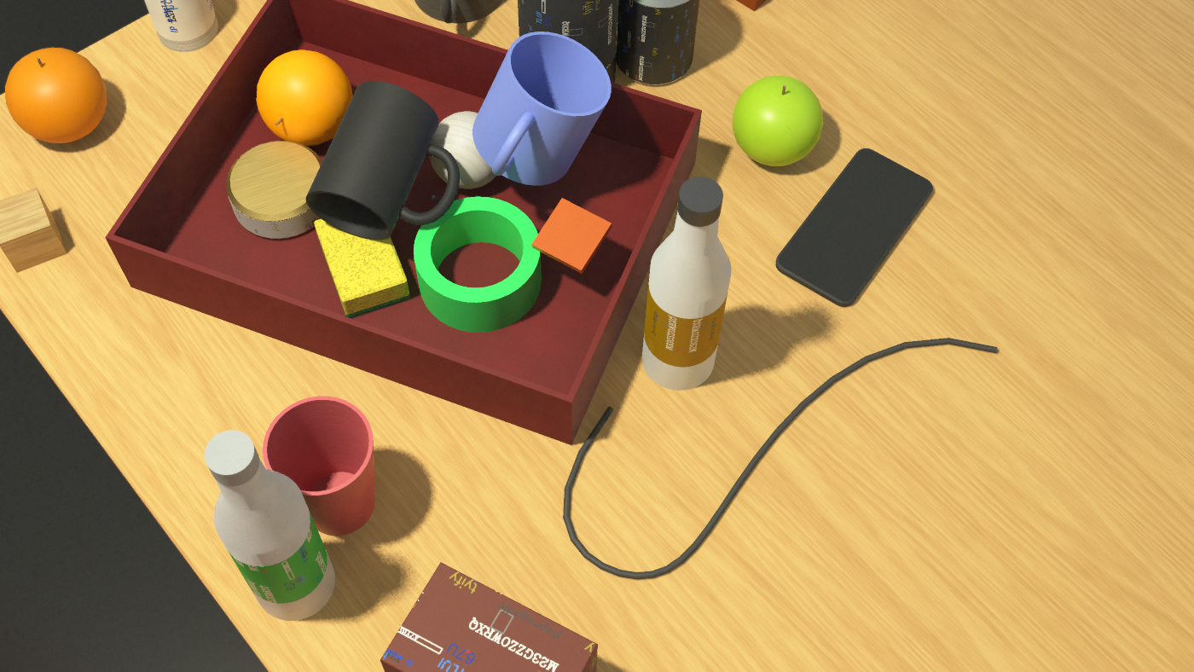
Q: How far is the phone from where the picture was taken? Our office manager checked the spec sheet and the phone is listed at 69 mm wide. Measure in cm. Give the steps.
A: Real span ≈ 6.9 cm (from the question)
Opposite edges: (819, 201), (889, 251)
Span in the image = √((889 - 819)² + (251 - 201)²) = 86 px
Focal length ≈ 1380 px
Depth = focal length × real span / span in the image = 1380 × 6.9 / 86 = 110.7 cm
